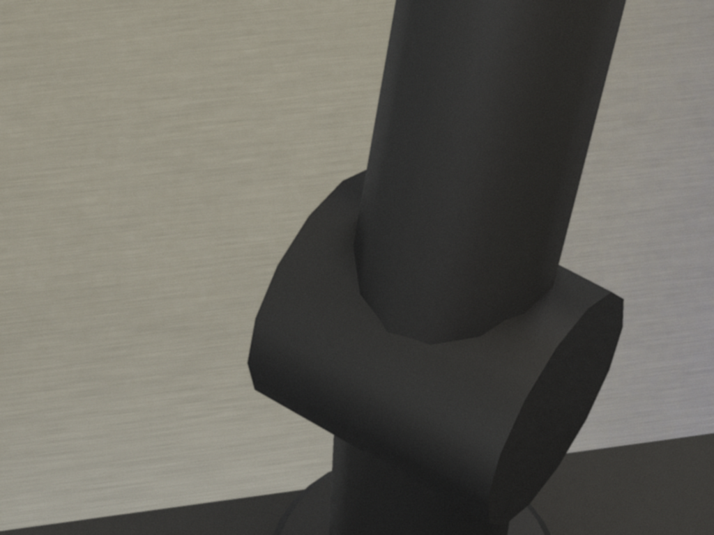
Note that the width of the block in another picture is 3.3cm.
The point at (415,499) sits 81.6cm from the camera.
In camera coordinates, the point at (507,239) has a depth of 72.5cm.
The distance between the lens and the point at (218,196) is 206.1cm.
